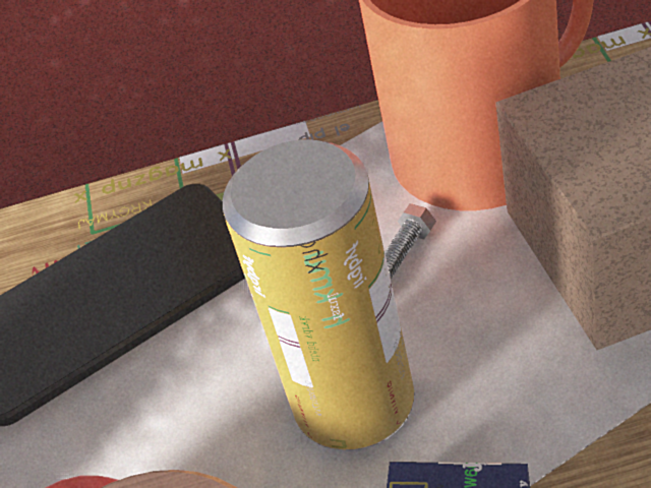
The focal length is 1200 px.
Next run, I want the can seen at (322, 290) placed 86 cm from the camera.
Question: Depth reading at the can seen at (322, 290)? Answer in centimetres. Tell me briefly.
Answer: Along the camera's viewing axis, the can seen at (322, 290) is 42.6 cm out.

